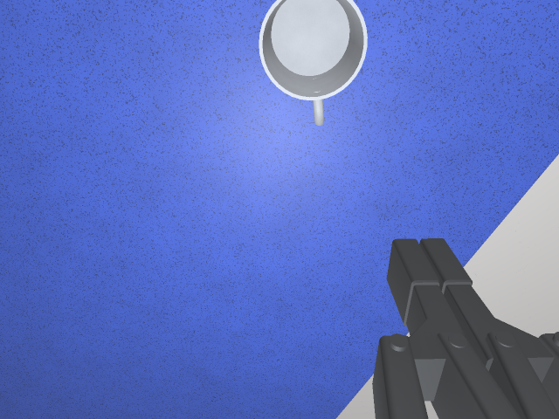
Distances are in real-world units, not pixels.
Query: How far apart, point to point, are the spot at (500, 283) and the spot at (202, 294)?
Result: 58.4 in
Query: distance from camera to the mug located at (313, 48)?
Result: 16.8 in
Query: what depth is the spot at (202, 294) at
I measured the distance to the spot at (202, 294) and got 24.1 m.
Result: Roughly 24.1 in. The 24.1 m figure must have the wrong number or unit.
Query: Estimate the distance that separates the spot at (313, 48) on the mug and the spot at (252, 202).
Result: 8.3 in
